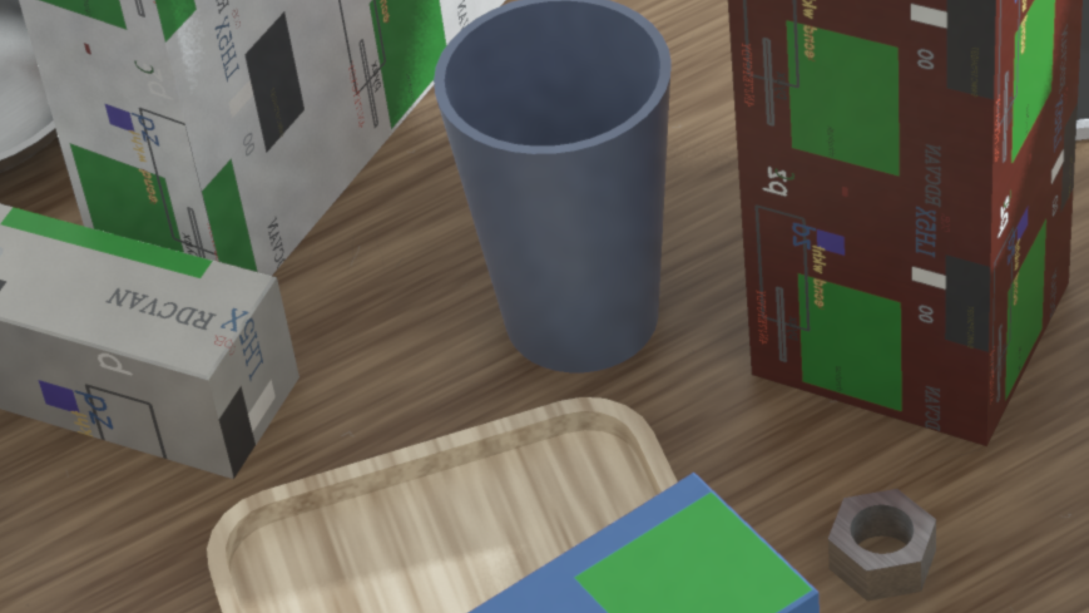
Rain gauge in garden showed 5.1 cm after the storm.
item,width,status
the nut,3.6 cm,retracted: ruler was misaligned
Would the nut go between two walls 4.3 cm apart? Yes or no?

Yes.

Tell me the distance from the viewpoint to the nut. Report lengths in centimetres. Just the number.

78.3

